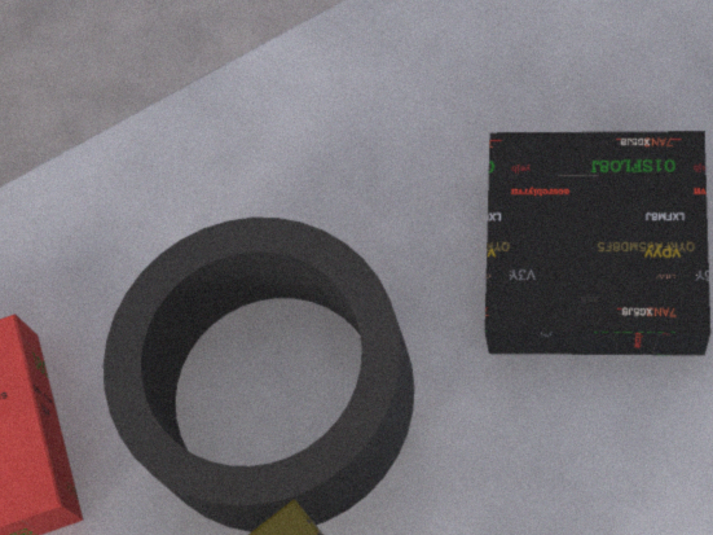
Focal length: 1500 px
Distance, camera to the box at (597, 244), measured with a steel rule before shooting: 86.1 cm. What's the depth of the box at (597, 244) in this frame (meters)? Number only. 0.861
